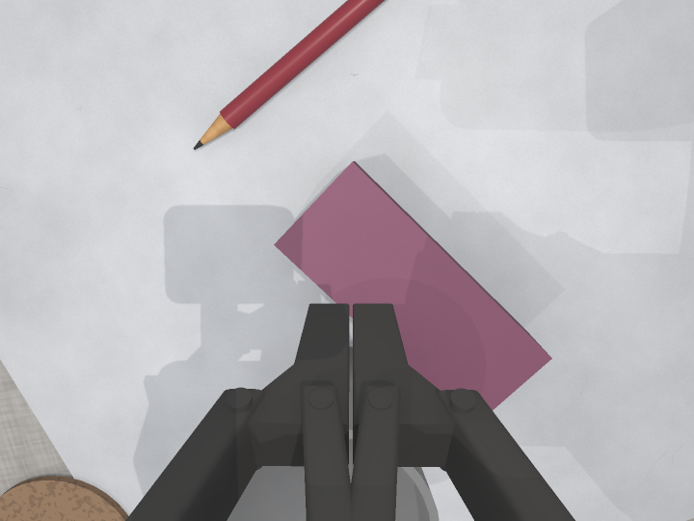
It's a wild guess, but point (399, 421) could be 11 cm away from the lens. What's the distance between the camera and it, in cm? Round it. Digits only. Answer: 9
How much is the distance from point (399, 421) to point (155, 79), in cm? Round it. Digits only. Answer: 21
